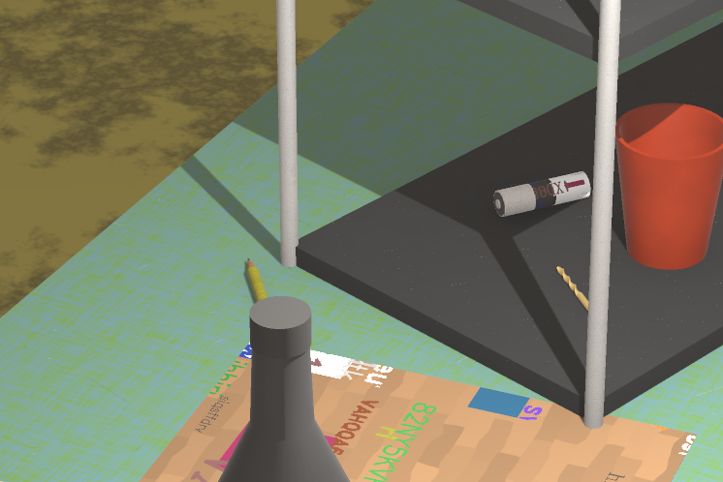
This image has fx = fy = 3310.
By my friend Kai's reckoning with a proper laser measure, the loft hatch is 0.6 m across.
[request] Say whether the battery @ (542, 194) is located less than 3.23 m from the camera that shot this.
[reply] Yes
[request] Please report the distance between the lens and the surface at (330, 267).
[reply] 2.19 m
